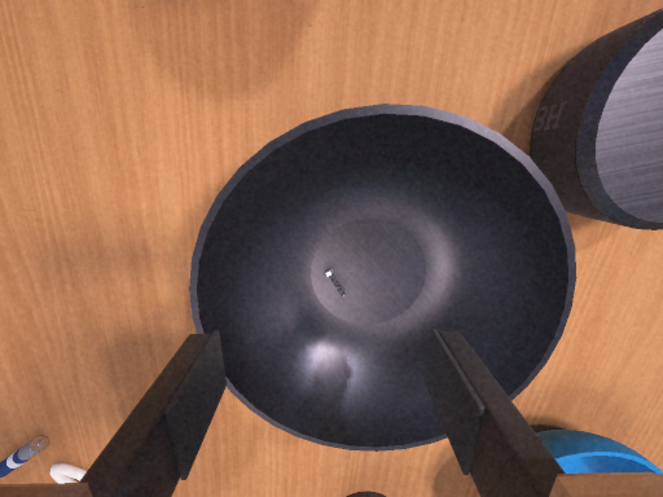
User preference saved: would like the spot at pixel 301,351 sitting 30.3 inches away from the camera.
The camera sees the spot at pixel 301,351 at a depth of 6.3 inches.
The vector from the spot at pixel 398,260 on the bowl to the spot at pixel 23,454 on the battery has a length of 11.2 inches.
